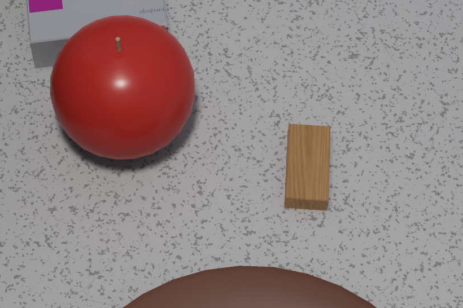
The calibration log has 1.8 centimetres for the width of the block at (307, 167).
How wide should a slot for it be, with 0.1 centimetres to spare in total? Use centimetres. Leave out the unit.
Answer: 1.9
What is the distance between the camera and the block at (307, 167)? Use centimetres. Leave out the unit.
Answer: 54.2
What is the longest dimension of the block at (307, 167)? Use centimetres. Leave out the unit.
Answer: 3.8
